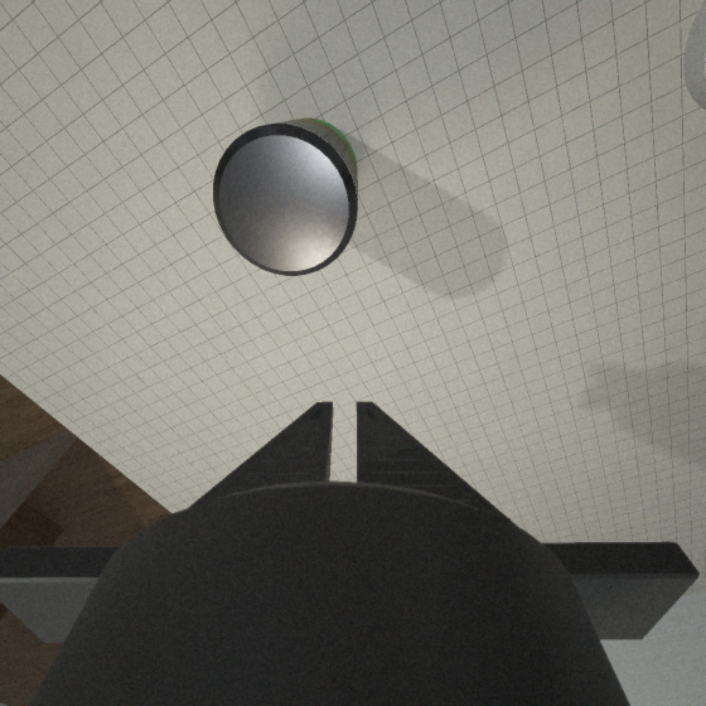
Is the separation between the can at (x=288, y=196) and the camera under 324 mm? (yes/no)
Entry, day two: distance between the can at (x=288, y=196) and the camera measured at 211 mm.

yes

